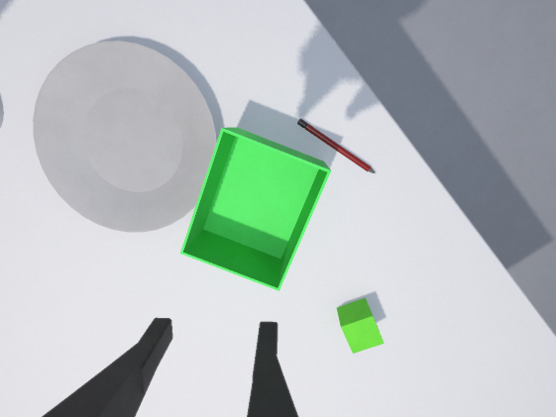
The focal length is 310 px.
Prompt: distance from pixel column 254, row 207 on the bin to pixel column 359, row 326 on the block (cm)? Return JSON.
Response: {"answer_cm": 19}

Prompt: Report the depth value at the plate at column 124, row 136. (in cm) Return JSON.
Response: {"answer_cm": 37}

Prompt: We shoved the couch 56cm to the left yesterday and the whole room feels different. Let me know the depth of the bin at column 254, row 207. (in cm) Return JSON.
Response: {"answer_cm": 38.5}

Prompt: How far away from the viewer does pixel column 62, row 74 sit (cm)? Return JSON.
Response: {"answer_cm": 33.9}

